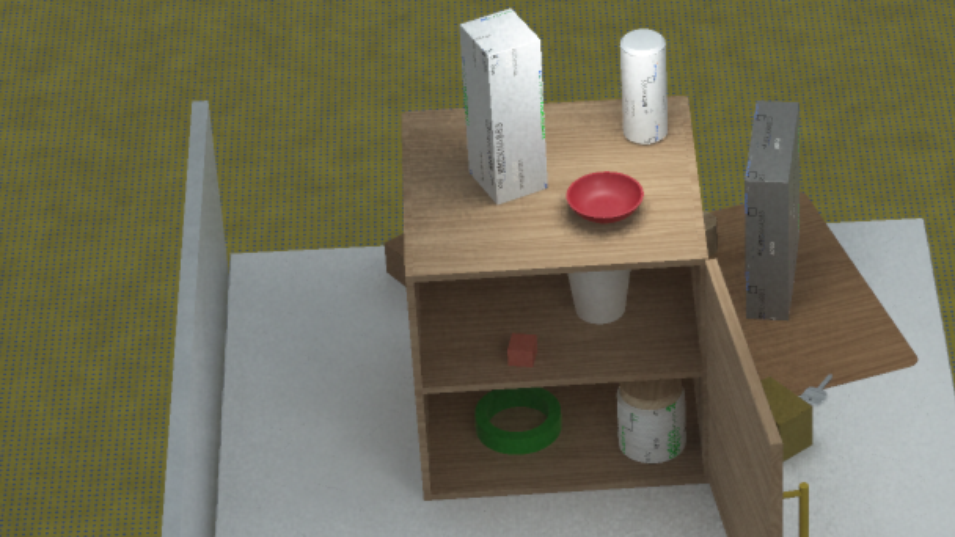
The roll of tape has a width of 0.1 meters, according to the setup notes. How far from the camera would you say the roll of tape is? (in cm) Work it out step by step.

Actual size = 10.0 cm (given)
Edge pixels: (477, 425), (560, 417)
Size in the image = √((560 - 477)² + (425 - 417)²) = 83 px
Focal length ≈ 3810 px
Depth = focal length · actual size / size in the image = 3810 · 10.0 / 83 = 459.0 cm
